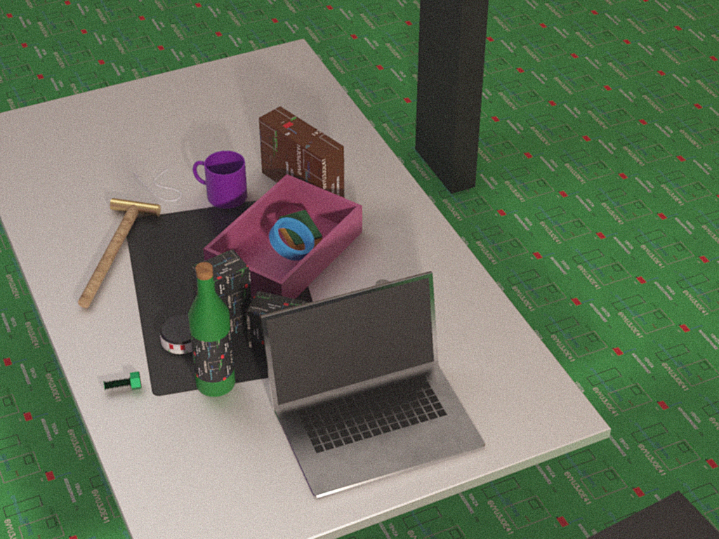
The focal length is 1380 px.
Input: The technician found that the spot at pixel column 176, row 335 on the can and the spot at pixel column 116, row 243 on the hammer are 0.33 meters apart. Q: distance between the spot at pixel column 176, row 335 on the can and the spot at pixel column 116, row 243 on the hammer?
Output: I get 0.33 meters.
